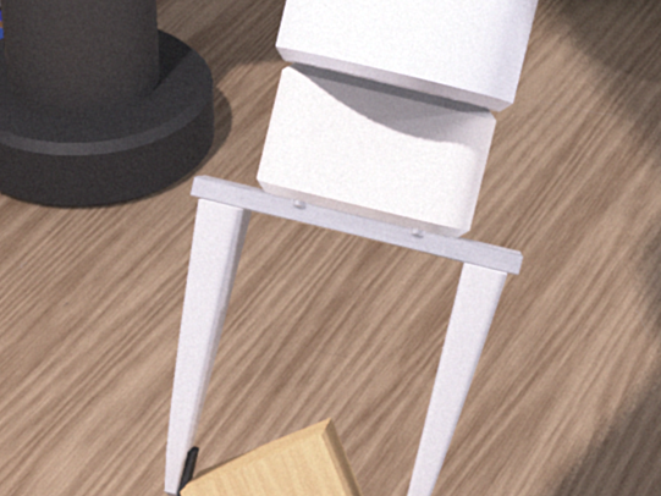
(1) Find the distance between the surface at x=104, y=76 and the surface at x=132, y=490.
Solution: 22.7 cm
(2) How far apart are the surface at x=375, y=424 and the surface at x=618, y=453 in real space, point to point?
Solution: 9.8 cm
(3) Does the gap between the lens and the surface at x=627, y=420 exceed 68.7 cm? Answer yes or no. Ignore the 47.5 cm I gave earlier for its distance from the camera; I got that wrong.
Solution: yes
